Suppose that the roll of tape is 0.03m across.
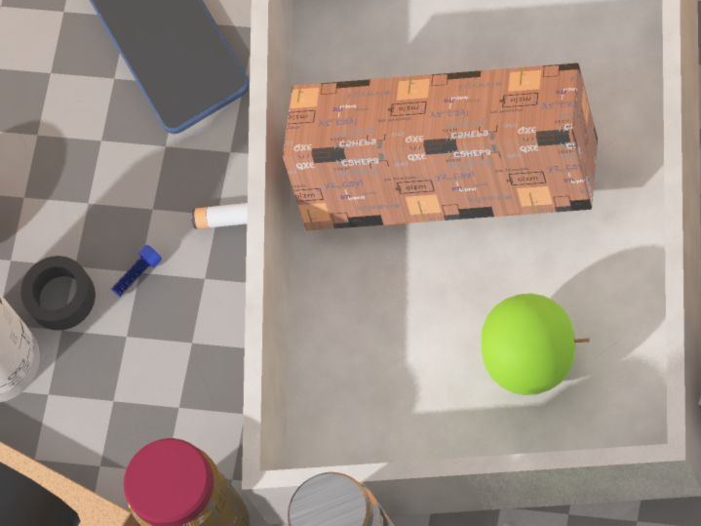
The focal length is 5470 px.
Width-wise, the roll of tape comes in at 0.03m.
